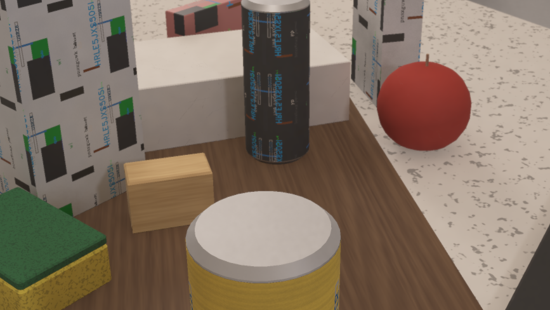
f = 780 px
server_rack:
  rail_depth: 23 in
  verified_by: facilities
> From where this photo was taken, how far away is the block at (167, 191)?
21.1 in
